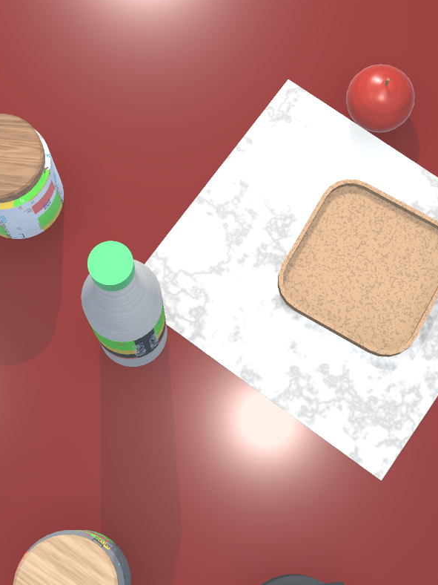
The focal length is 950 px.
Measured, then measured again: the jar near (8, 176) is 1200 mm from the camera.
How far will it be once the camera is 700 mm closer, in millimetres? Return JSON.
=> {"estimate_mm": 500}
